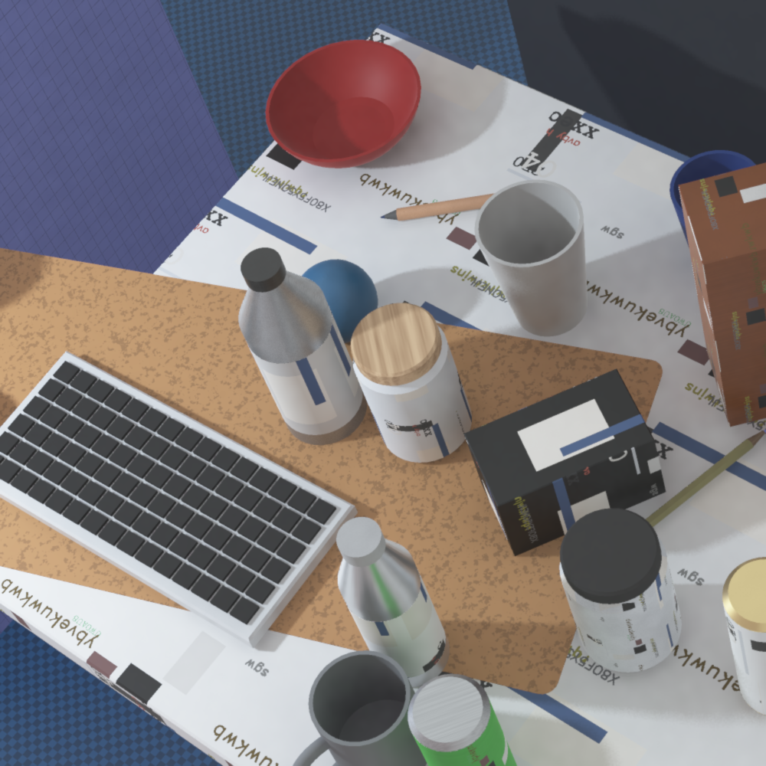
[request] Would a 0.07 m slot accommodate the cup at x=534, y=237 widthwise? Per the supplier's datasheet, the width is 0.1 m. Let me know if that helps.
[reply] No.
